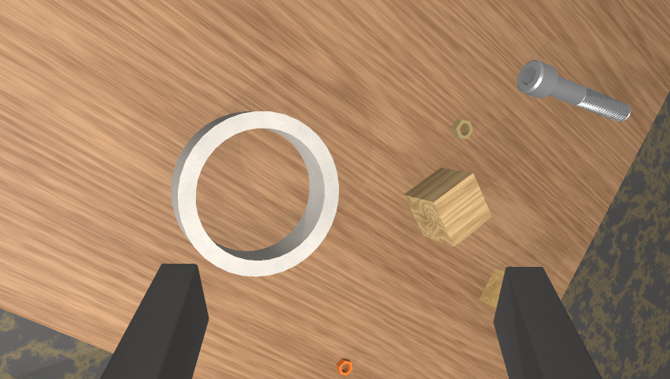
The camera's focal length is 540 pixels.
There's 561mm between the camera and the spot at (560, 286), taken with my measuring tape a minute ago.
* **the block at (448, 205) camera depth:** 433mm
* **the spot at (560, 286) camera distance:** 561mm
